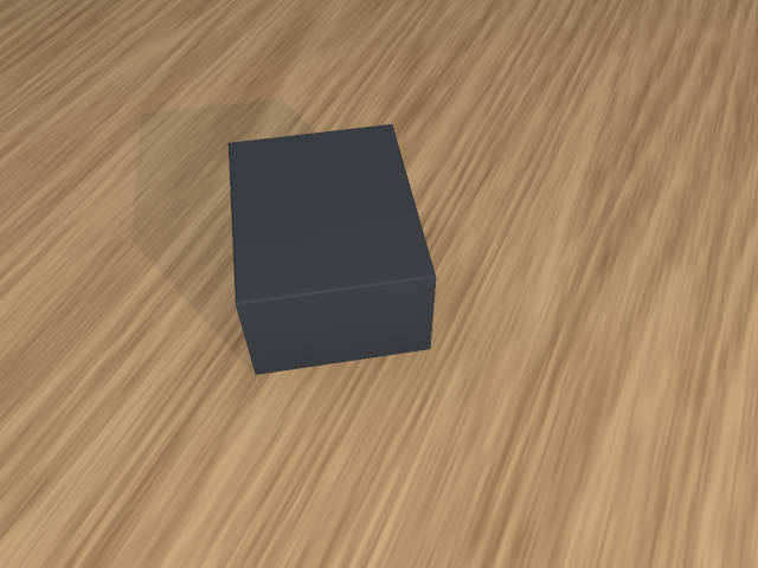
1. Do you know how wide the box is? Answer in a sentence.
I'd say 2.7 in.
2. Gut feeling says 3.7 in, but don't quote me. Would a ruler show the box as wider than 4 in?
No
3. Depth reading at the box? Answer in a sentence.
It's 9.8 in away.
